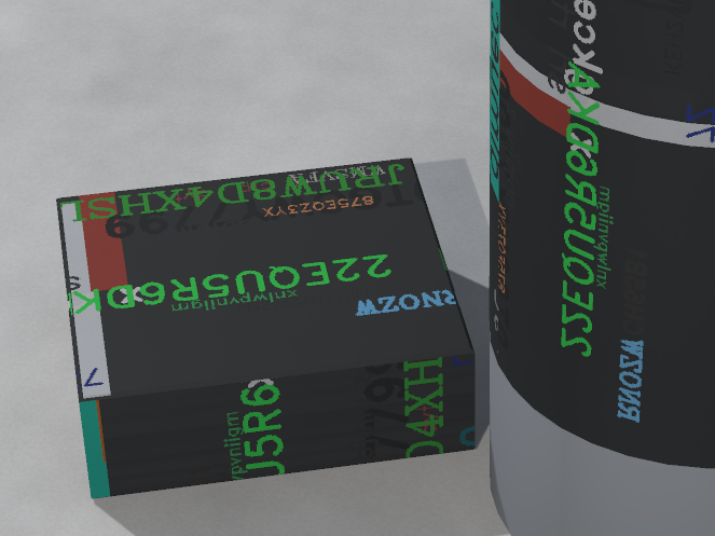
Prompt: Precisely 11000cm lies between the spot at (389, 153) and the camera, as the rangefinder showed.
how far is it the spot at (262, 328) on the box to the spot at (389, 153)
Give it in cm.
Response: About 11.5cm.

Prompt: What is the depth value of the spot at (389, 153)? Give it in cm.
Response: 11000cm can't be right. It looks like about 63cm.

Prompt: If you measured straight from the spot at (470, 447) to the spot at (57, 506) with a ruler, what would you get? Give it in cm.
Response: Looks like 8.9cm.

